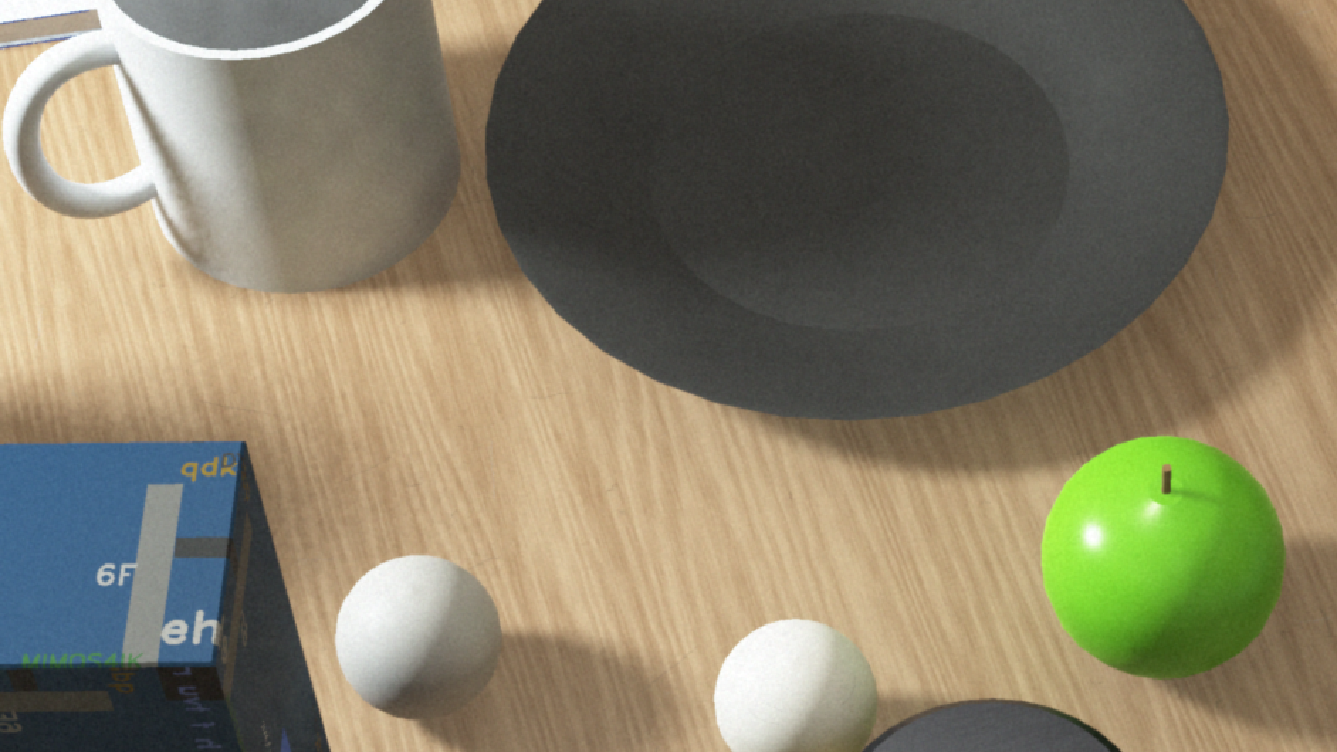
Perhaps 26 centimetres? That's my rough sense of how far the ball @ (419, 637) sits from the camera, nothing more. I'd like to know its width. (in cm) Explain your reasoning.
Distance: about 103.0 cm
Edges: (360, 579), (476, 695)
Apparent span = sqrt((476 - 360)^2 + (695 - 579)^2) = 164 px
Focal length: about 3920 px
Actual span = distance * apparent span / focal length = 103.0 * 164 / 3920 = 4.3 cm
